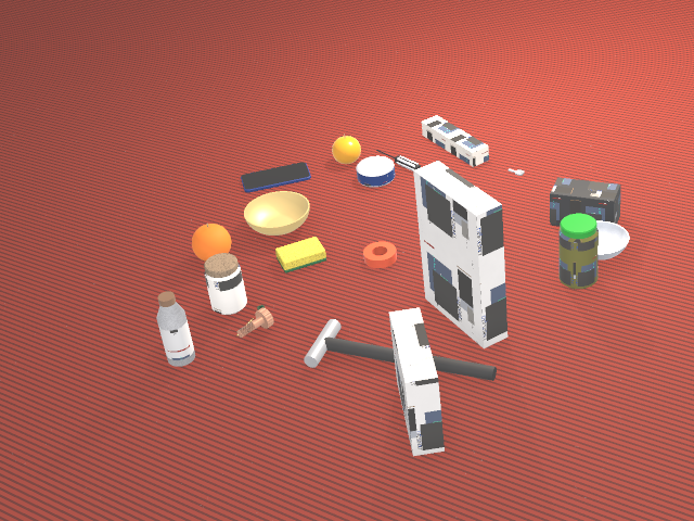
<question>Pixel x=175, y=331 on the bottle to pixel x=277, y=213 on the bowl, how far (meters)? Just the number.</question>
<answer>0.51</answer>
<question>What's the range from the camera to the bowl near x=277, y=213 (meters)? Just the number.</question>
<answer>2.51</answer>
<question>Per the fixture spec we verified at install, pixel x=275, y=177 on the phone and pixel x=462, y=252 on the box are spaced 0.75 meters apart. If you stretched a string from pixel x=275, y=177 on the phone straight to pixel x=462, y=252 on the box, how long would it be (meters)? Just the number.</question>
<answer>0.75</answer>
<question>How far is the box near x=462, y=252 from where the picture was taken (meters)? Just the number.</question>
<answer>2.01</answer>
